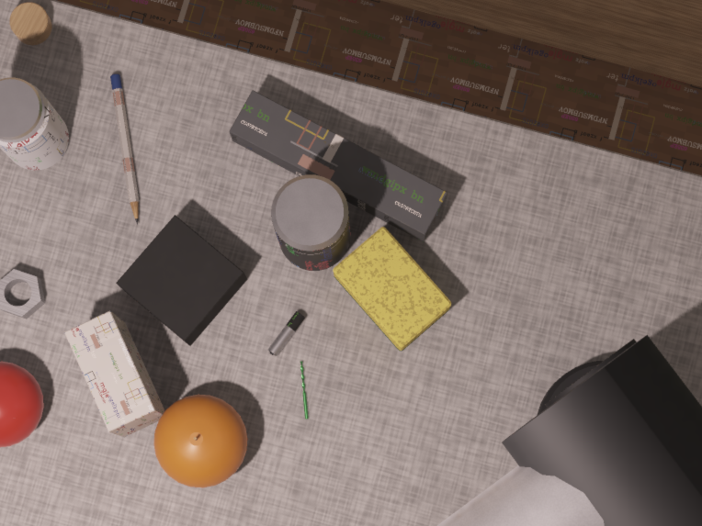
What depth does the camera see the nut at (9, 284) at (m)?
1.507 m
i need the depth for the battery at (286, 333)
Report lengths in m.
1.501 m
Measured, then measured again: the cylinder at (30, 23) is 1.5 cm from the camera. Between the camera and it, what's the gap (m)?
I think there's been a mix-up: it looks like 1.538 m, not 1.5 cm.
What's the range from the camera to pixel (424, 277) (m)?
1.48 m
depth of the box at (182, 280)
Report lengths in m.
1.474 m
